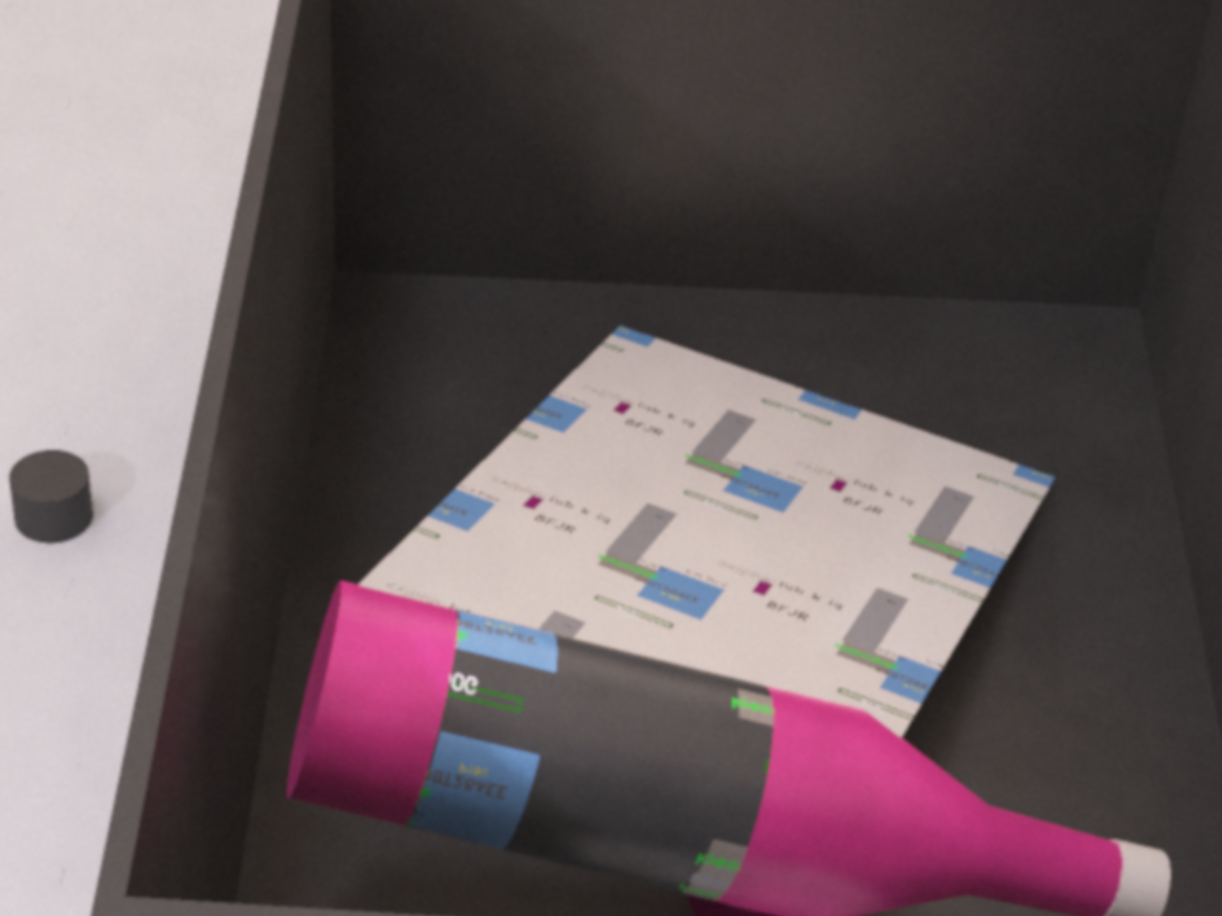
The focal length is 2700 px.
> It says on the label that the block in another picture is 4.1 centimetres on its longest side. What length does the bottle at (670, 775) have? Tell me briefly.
About 30.6 centimetres.
